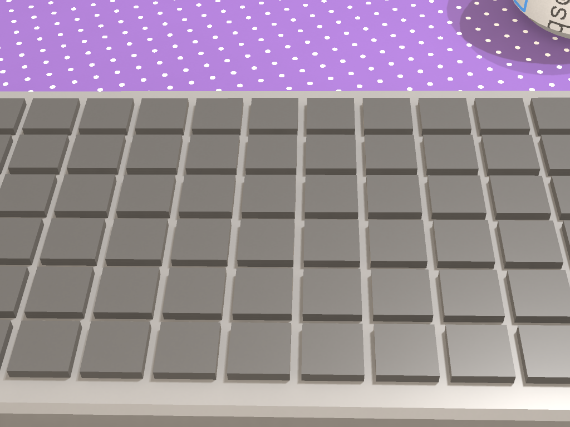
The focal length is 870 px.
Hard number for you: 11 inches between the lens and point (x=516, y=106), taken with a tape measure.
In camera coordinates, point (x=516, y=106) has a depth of 11 inches.
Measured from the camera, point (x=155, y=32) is 13 inches away.
